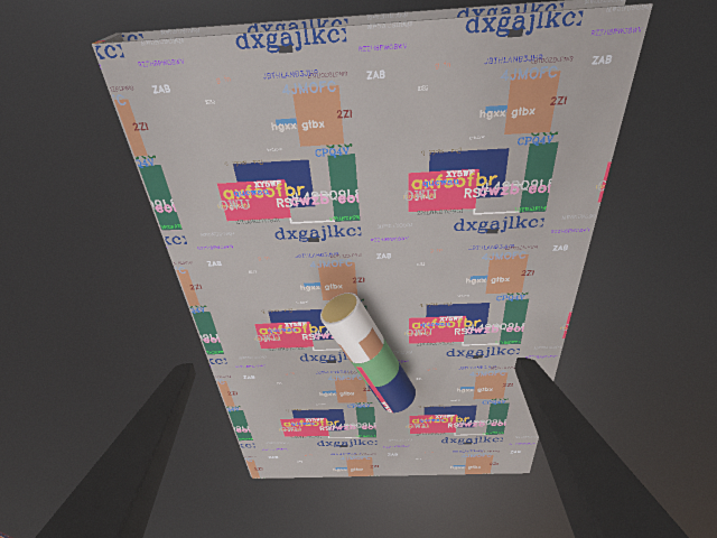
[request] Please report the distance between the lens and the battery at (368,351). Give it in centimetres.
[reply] roughly 15.8 centimeters
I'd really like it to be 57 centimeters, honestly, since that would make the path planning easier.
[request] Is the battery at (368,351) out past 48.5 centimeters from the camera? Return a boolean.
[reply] false
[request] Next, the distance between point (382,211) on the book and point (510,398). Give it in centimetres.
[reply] roughly 10.1 centimeters
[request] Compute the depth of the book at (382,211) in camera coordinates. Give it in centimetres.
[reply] roughly 14.2 centimeters
